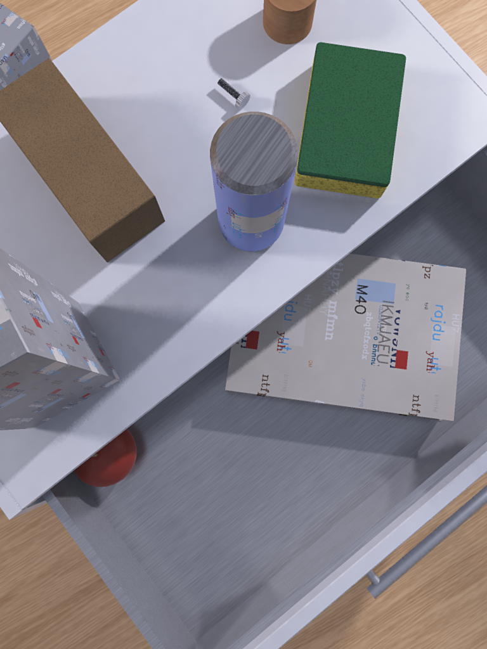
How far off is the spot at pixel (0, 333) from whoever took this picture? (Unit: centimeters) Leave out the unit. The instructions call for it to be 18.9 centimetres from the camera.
27.5

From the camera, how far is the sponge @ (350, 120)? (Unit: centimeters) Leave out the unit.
47.4

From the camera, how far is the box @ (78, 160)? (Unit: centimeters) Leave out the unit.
44.1

